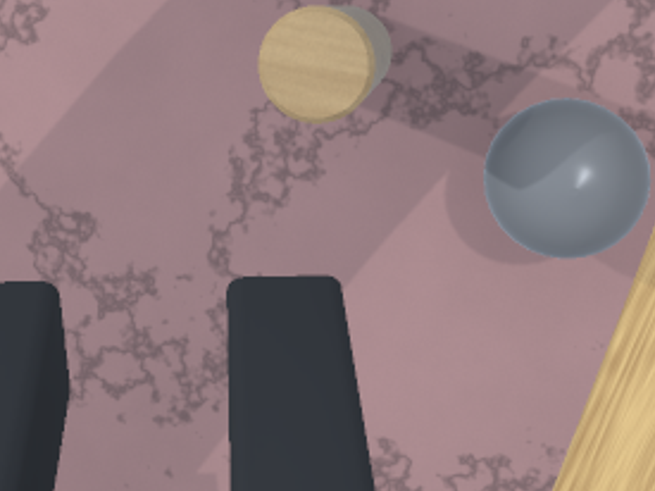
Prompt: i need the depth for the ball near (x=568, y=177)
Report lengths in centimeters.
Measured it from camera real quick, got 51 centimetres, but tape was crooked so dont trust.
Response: approximately 25.4 centimetres

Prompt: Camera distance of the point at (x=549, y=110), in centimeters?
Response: approximately 26.3 centimetres

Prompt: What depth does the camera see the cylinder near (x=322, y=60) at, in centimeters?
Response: approximately 22.6 centimetres

